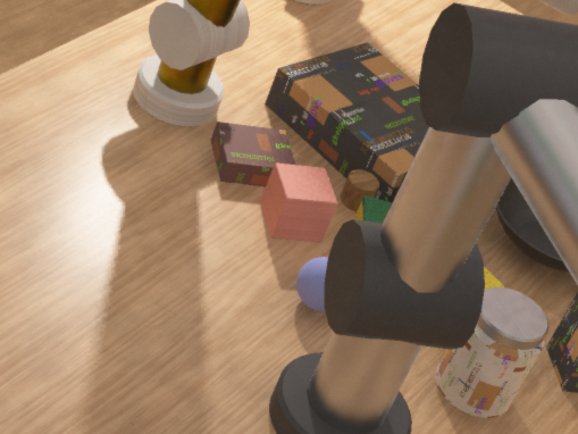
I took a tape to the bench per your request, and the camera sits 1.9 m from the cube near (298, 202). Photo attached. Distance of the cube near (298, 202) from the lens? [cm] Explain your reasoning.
Depth = 190.0 cm (given)
So the depth is 190.0 cm.
